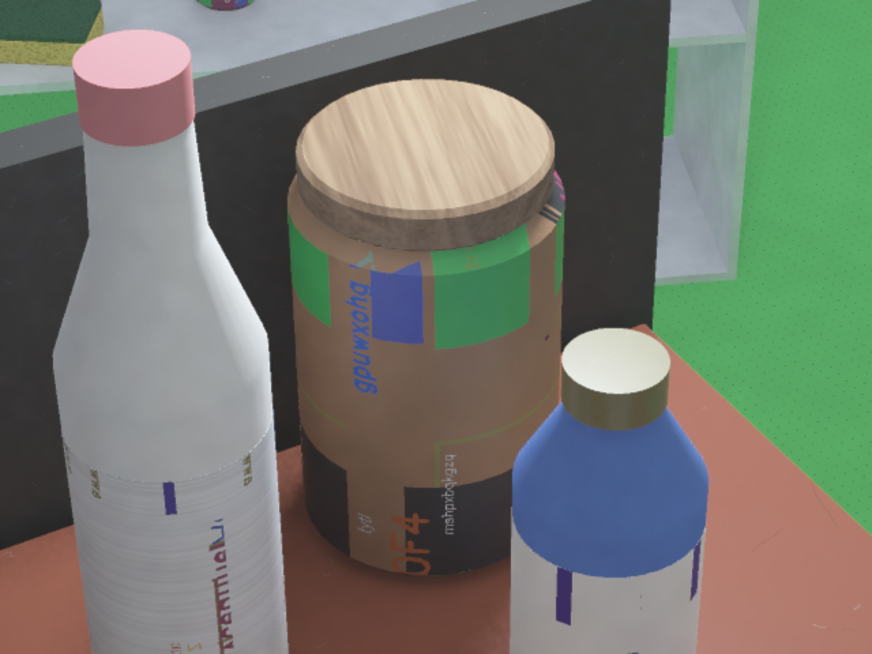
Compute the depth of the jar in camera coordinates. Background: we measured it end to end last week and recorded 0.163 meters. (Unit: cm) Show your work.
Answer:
Actual size = 16.3 cm (your figure)
Edge pixels: (425, 79), (425, 575)
Size in pixels = 575 - 79 = 496 px
Focal length ≈ 2310 px
Distance = focal length · actual size / size in pixels = 2310 · 16.3 / 496 = 75.9 cm
